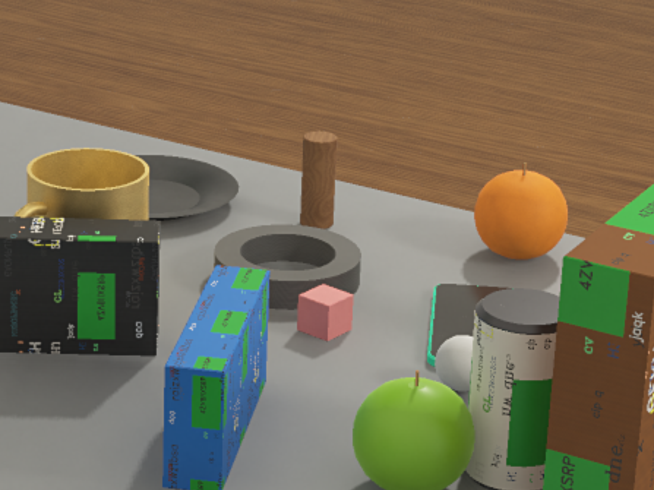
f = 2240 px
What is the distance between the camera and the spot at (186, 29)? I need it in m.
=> 5.12
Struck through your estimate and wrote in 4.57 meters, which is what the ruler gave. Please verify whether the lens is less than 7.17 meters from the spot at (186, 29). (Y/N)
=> Y
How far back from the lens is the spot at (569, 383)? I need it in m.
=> 1.21
